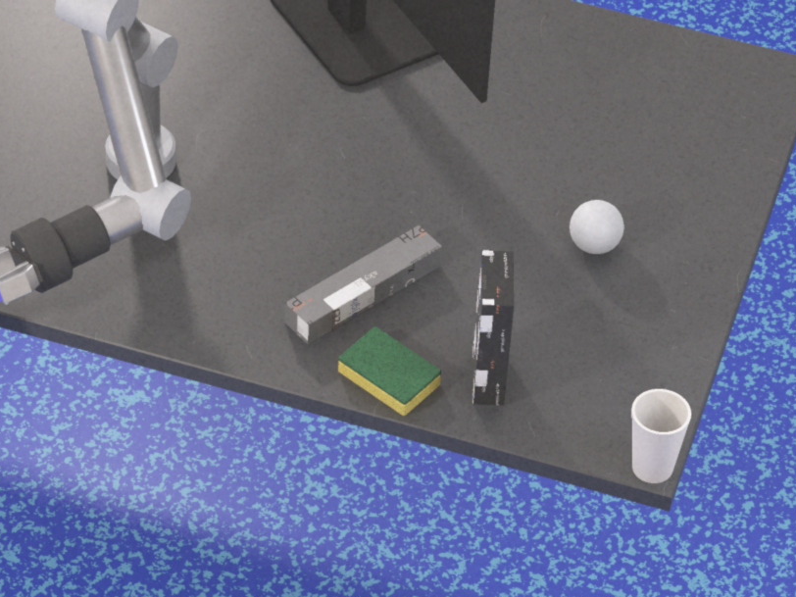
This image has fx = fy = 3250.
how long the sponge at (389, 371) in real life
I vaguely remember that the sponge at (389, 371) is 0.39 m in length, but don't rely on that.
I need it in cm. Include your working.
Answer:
Distance ≈ 387.1 cm
Edges: (352, 345), (426, 396)
Apparent span = sqrt((426 - 352)^2 + (396 - 345)^2) = 90 px
Real span = distance * apparent span / focal length = 387.1 * 90 / 3250 = 10.7 cm
